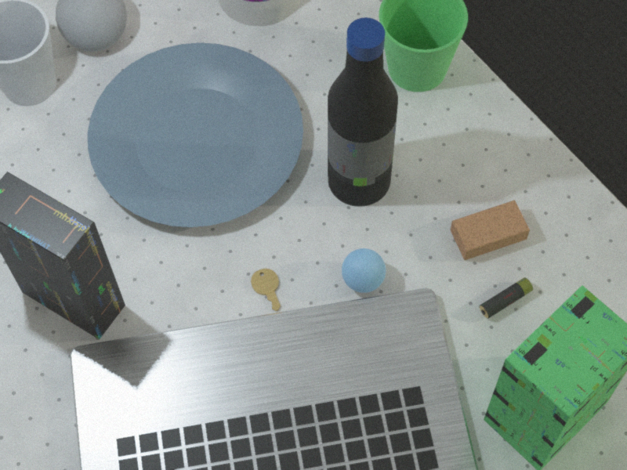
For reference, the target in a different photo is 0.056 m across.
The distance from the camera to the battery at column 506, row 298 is 1.081 m.
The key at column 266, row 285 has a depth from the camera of 1.101 m.
